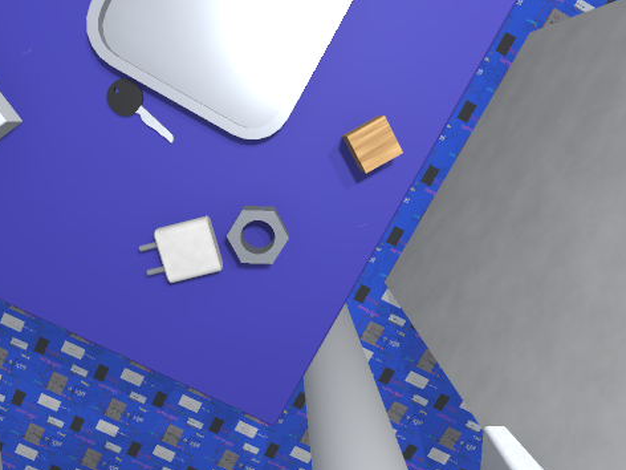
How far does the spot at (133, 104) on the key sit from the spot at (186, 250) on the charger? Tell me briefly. They're about 10.9 cm apart.
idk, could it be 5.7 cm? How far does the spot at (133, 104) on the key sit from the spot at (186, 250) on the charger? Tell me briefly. ~10.9 cm
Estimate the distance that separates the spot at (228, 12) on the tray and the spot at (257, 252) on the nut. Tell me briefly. About 16.6 cm, straight-line.
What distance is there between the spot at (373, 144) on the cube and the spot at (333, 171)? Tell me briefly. Estimated: 4.2 cm.
